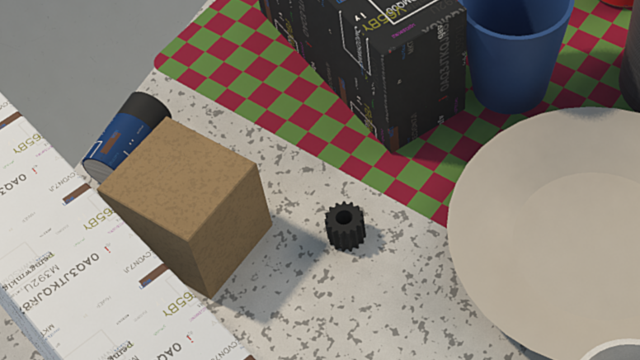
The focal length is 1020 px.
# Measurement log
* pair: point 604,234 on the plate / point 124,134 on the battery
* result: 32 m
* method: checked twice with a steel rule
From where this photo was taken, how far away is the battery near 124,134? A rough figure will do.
roughly 68 cm
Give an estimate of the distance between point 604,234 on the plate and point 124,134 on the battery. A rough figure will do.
About 32 cm, going by the photo. Is 32 m a typo?
